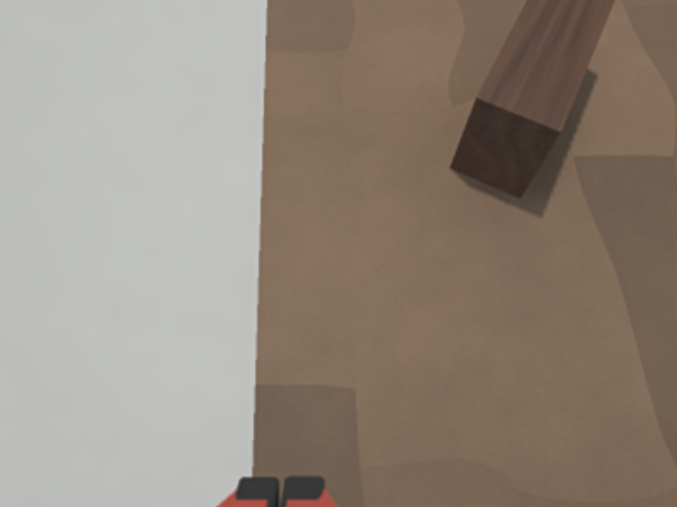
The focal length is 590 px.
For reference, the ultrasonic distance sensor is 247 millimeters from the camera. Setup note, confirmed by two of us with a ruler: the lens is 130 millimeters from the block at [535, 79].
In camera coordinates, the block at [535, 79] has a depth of 130 millimeters.
